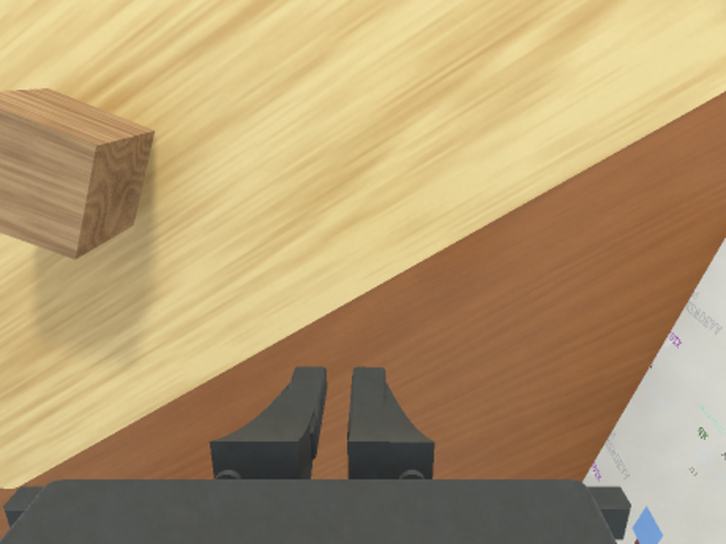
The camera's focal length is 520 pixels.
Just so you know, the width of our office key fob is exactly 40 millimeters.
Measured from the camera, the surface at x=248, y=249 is 194 millimeters away.
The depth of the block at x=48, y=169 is 150 millimeters.
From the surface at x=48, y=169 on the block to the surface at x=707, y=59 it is 202 millimeters.
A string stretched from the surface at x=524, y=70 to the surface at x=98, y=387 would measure 207 millimeters.
